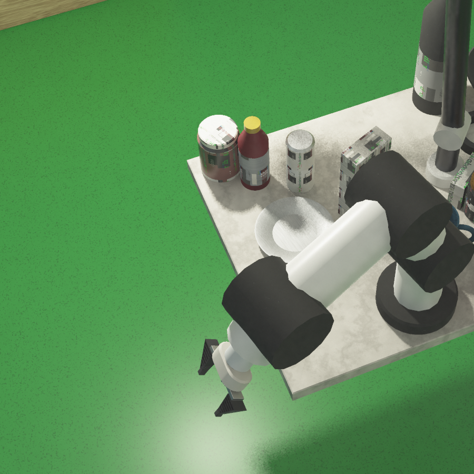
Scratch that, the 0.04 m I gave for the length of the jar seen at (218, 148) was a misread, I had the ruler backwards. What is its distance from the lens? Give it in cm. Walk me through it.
True size ≈ 12.9 cm
Opposite edges: (218, 115), (218, 181)
Apparent size = 181 - 115 = 66 px
Focal length ≈ 1080 px
Depth = focal length * true size / apparent size = 1080 * 12.9 / 66 = 211.1 cm
